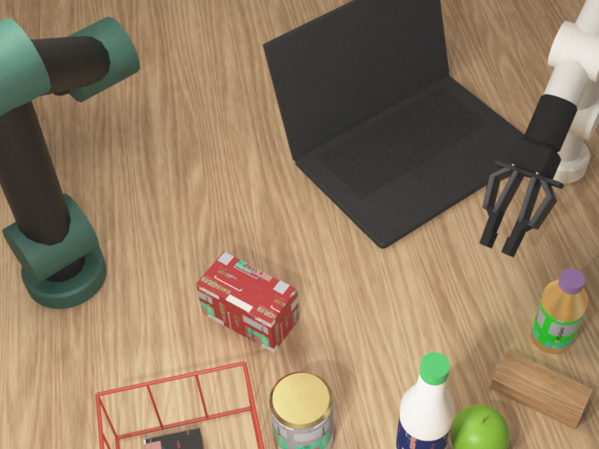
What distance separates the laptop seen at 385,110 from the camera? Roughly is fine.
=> 144 centimeters
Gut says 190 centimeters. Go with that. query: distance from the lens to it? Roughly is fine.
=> 144 centimeters
